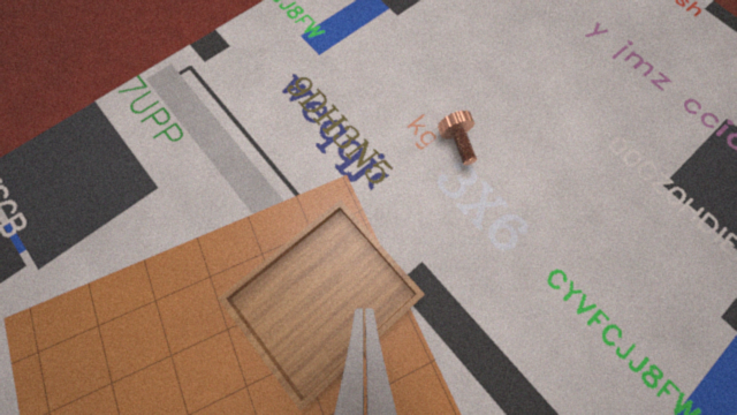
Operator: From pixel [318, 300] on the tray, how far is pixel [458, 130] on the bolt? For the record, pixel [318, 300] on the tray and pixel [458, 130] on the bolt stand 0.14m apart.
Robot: 0.14m.
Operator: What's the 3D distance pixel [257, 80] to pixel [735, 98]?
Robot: 0.358m.
